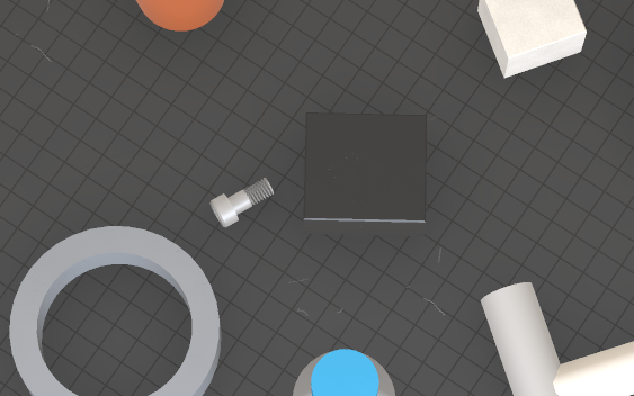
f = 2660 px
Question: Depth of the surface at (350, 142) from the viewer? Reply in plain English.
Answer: I'd say 1.32 m.

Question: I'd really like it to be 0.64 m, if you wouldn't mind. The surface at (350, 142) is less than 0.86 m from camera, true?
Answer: no

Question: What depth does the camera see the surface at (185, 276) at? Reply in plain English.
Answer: Looks like 1.3 m.

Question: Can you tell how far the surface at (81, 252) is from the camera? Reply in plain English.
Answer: It's about 1.31 m away.

